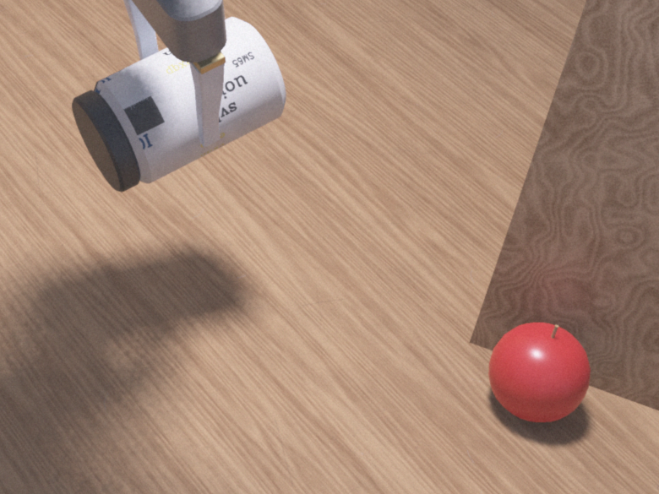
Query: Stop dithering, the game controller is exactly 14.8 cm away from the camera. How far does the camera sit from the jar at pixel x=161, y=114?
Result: 91.4 cm.
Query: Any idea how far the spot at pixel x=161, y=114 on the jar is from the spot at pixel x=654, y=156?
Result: 32.2 cm or so.
